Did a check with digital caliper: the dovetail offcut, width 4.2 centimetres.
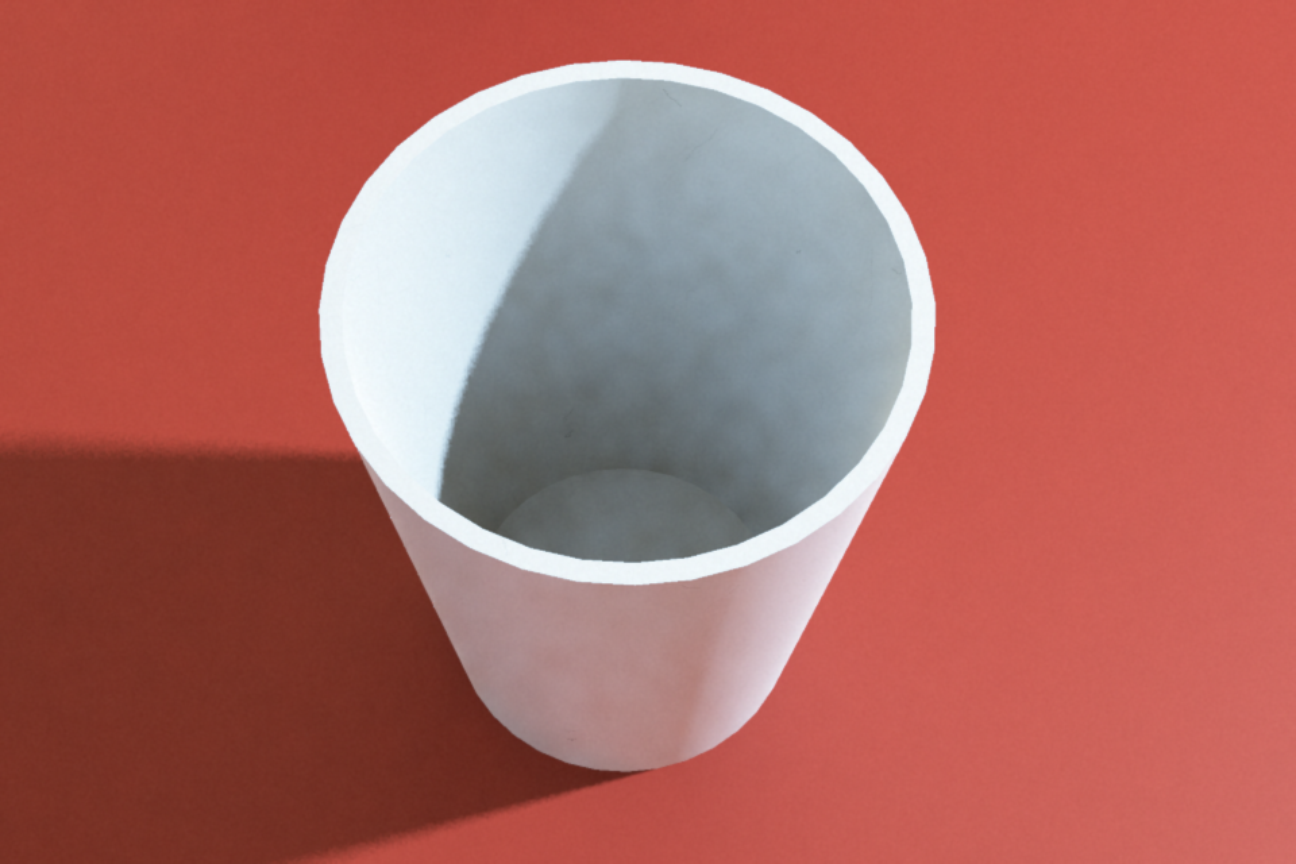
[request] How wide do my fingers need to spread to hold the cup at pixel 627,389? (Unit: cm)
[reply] Around 8 centimetres, I'd say.
